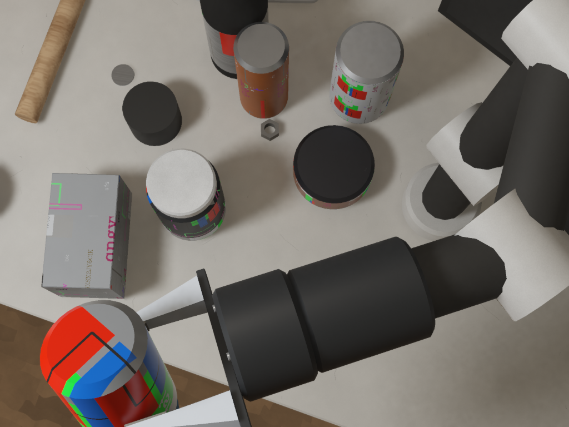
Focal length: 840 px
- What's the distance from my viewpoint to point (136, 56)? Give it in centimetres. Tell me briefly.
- Looks like 93.4 cm.
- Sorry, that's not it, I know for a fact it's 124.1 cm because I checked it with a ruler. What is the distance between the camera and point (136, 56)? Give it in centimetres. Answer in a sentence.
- That's given as 124.1 cm.
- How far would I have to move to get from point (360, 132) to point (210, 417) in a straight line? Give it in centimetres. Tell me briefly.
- 65.8 cm
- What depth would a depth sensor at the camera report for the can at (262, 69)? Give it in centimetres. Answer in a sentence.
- The camera is 104.8 cm from the can at (262, 69).
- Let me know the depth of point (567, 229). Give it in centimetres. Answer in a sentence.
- The camera is 116.9 cm from point (567, 229).
